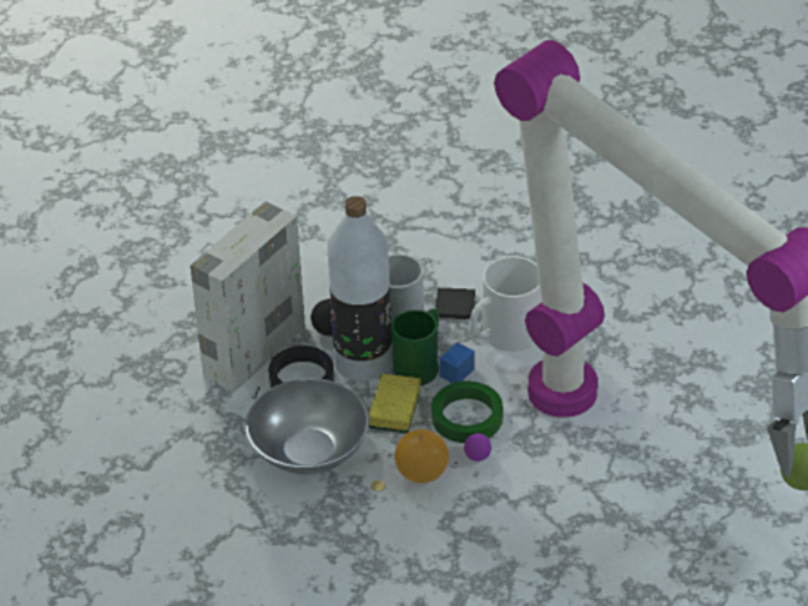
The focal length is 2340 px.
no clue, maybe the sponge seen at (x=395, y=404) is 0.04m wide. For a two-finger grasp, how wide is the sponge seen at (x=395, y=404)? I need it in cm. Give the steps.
Distance from the camera: about 341.5 cm
Opposite edges: (373, 397), (415, 409)
Apparent size = sqrt((415 - 373)^2 + (409 - 397)^2) = 44 px
Physical size = distance from the camera * apparent size / focal length = 341.5 * 44 / 2340 = 6.4 cm
